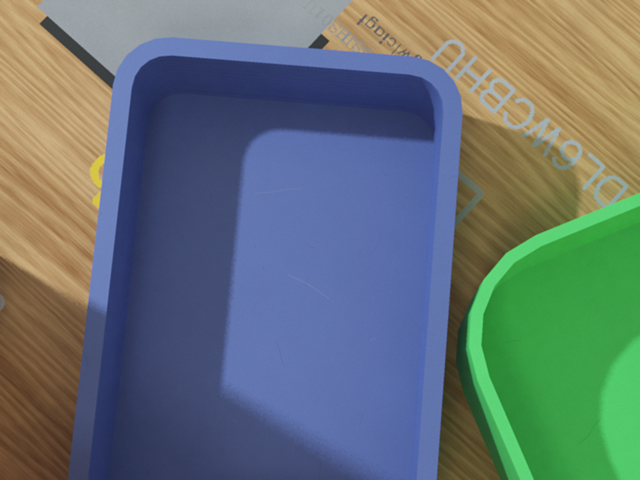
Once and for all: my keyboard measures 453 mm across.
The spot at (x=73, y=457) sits 455 mm from the camera.
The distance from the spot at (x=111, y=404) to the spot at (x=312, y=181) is 101 mm.
